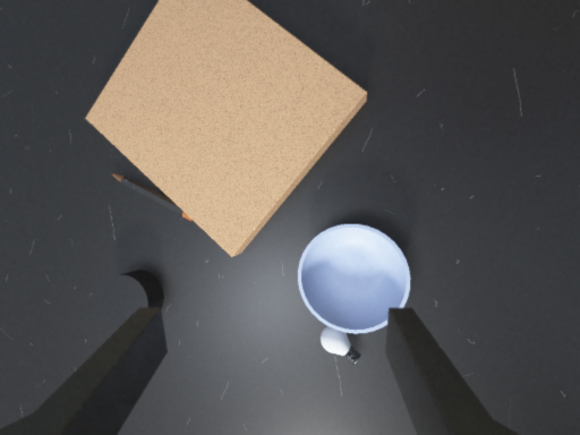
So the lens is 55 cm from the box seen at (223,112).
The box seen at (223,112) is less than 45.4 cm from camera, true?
no
